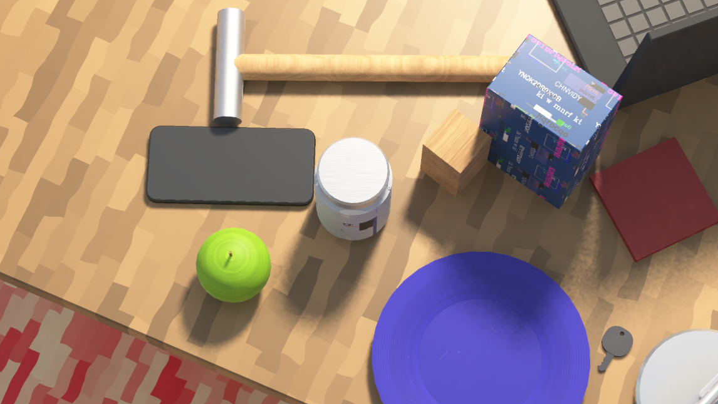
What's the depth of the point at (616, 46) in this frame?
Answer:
~1.55 metres
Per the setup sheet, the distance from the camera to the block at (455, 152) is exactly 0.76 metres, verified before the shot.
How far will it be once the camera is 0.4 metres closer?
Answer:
0.36 metres
